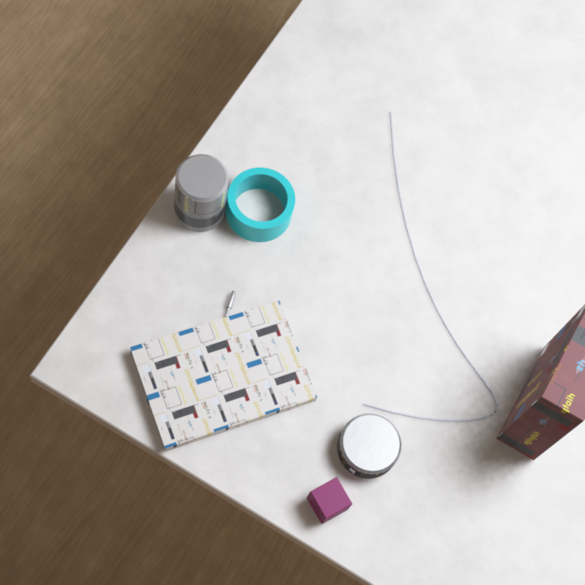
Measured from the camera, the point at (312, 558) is 231cm away.
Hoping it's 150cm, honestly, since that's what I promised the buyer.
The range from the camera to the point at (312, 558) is 231cm.
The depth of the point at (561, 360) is 151cm.
